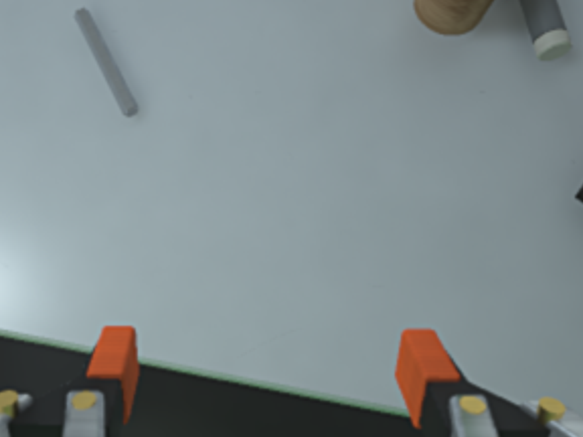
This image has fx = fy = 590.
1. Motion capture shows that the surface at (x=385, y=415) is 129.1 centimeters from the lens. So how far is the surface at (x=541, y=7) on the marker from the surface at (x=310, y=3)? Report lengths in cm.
Approximately 14.3 centimeters.
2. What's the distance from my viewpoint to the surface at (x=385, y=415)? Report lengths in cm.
129.1 centimeters.
